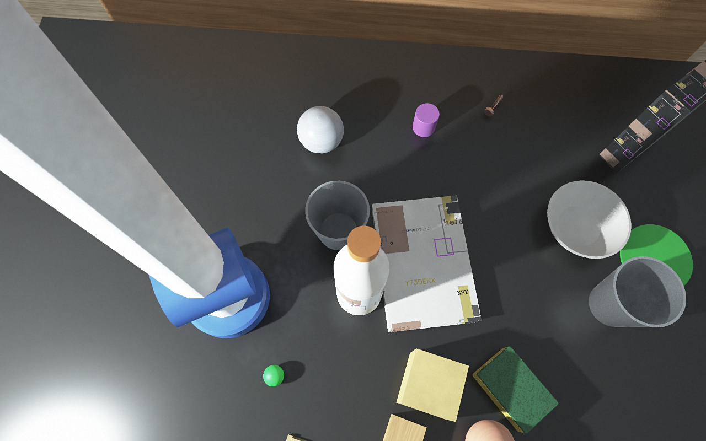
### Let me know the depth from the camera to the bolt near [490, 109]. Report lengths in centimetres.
73.5

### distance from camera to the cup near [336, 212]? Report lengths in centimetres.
68.6

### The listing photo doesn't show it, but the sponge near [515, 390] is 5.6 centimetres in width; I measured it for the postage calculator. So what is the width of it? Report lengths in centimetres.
5.6

